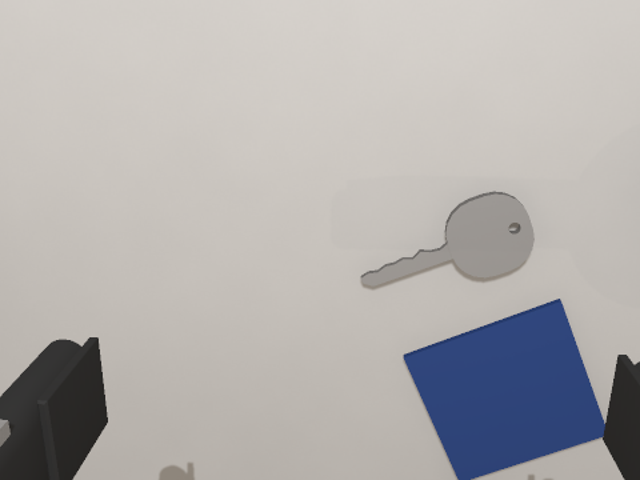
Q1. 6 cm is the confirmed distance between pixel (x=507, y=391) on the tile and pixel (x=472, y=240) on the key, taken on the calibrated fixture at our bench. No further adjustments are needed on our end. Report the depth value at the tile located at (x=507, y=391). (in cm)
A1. 23.7

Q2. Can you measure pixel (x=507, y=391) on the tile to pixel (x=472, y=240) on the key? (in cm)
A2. 6

